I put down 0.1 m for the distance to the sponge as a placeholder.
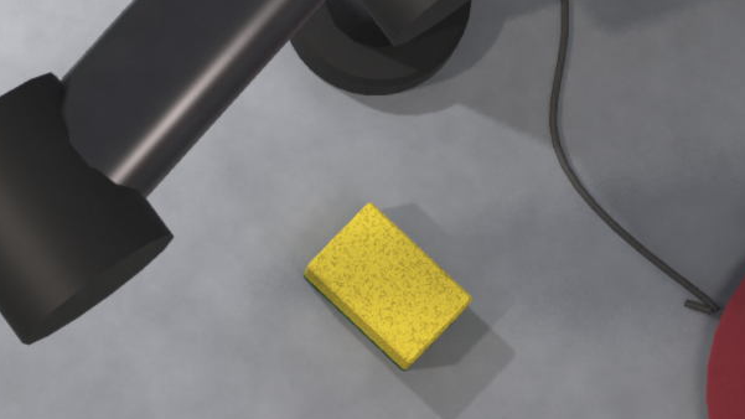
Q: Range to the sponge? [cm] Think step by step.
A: Actual size ~ 9.5 cm
Edges: (335, 237), (438, 335)
Size in pixels = sqrt((438 - 335)**2 + (335 - 237)**2) = 142 px
Focal length ~ 3870 px
Depth = focal length * actual size / size in pixels = 3870 * 9.5 / 142 = 258.9 cm
